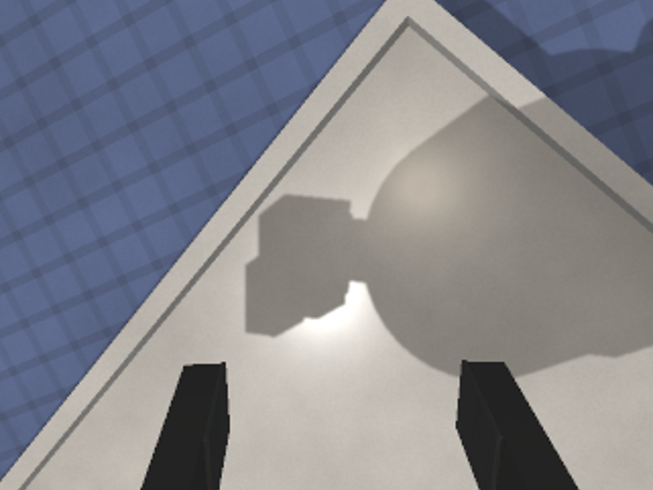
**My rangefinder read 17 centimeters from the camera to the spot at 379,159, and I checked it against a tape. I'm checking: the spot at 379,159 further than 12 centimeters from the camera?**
Yes.

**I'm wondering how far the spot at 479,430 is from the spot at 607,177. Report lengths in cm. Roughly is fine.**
7

